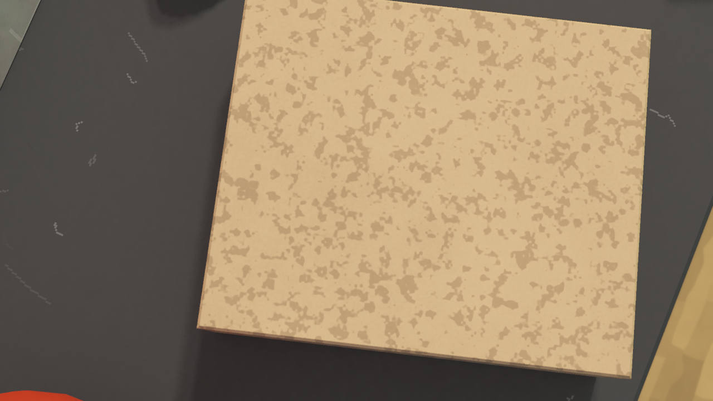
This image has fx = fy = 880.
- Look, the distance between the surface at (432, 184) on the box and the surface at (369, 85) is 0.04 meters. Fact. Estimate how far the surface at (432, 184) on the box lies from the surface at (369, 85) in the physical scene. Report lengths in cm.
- 4 cm
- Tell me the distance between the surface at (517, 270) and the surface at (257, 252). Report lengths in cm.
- 8.5 cm
